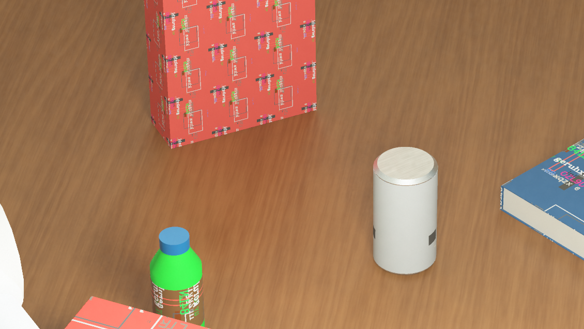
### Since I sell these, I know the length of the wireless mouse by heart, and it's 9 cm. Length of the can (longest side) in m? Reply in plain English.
About 0.13 m.

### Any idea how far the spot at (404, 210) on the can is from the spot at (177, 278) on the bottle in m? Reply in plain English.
approx 0.25 m

